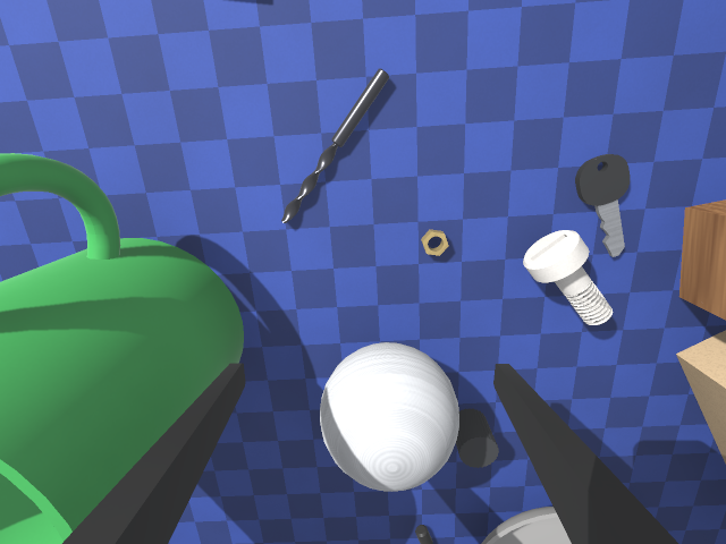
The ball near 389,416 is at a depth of 12.9 cm.
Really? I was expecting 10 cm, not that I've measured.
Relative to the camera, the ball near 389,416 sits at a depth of 12.9 cm.
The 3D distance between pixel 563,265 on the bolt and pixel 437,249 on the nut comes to 4.8 cm.
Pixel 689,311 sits 17 cm from the camera.
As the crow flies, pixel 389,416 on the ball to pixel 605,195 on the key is 12.1 cm.
